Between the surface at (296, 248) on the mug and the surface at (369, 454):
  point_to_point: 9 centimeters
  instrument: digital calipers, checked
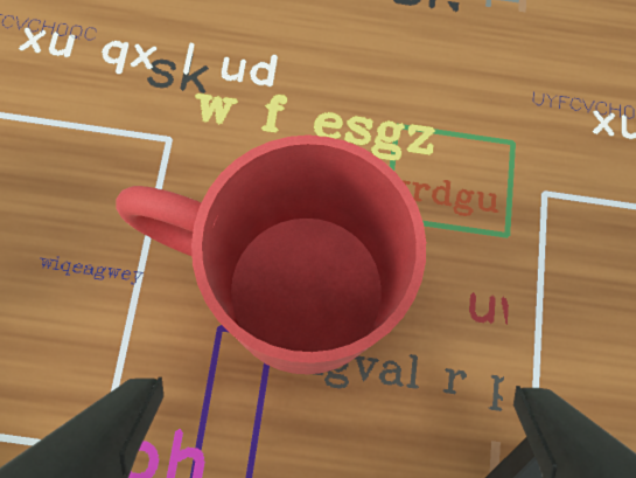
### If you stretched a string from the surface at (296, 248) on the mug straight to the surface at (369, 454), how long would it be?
9 centimeters.

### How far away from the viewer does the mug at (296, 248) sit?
25.5 centimeters.

